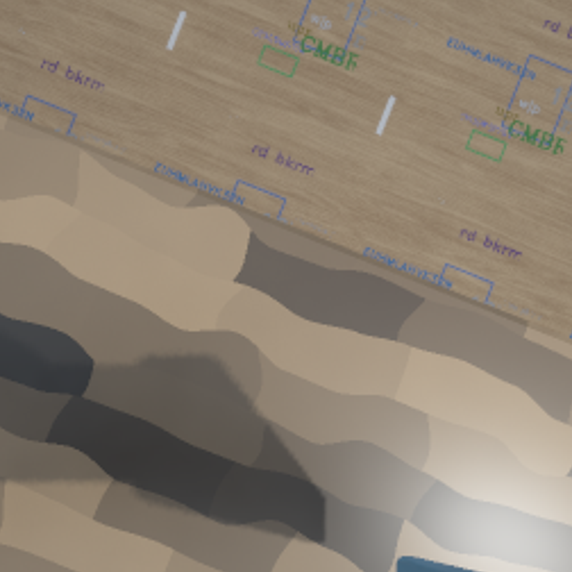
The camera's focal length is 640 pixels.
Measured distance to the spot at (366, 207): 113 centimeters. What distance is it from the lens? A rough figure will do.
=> From what you told me, 113 centimeters.
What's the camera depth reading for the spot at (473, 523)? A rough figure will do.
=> Depth: 21 centimeters.
